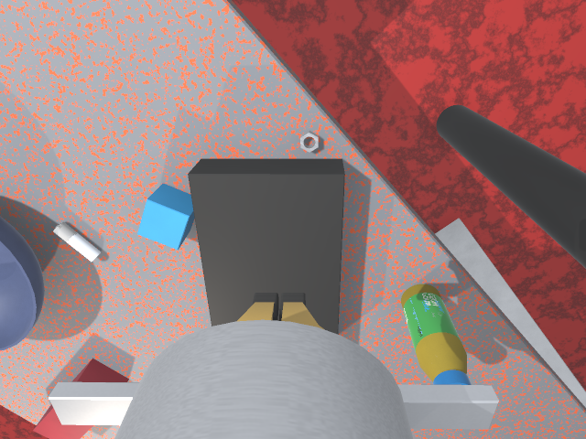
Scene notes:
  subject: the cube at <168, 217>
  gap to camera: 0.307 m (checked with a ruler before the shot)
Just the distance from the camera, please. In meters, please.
0.307 m.
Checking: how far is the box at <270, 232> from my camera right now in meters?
0.305 m.
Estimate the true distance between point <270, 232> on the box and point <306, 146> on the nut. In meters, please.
0.075 m.
